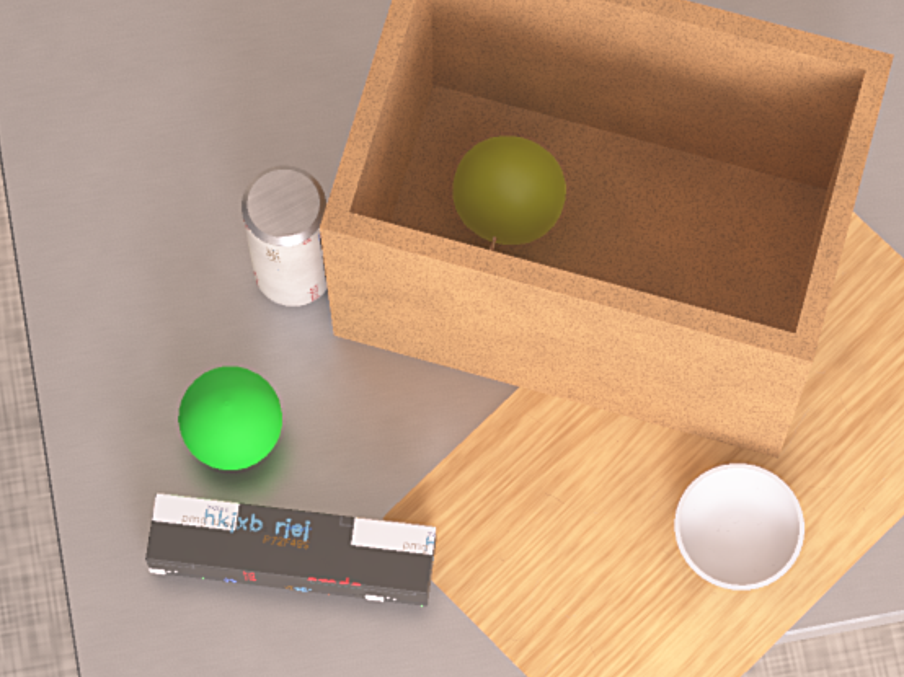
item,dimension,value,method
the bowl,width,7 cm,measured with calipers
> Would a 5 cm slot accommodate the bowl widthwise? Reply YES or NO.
NO
